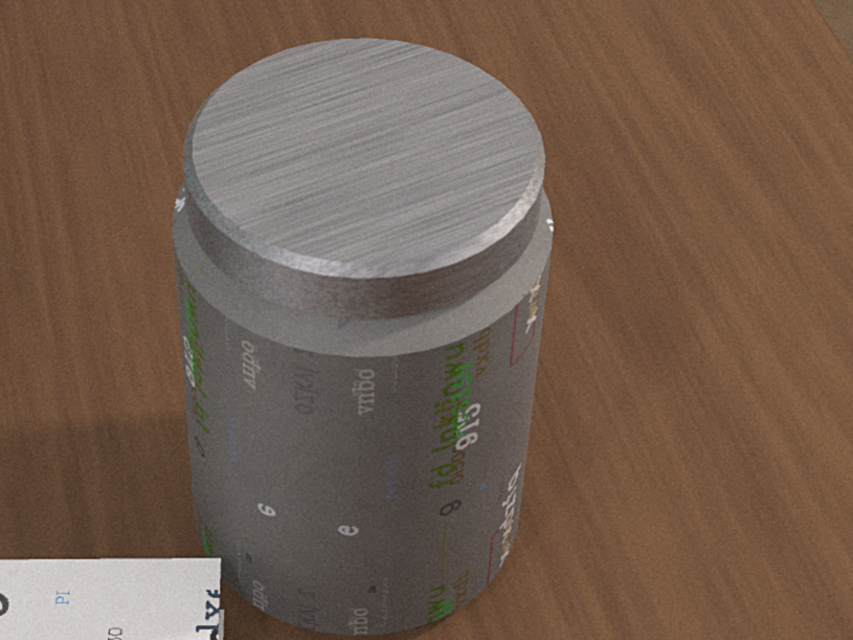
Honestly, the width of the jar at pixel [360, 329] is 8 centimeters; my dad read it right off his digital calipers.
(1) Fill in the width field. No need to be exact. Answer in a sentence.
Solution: The width of the jar at pixel [360, 329] is 8 centimeters.
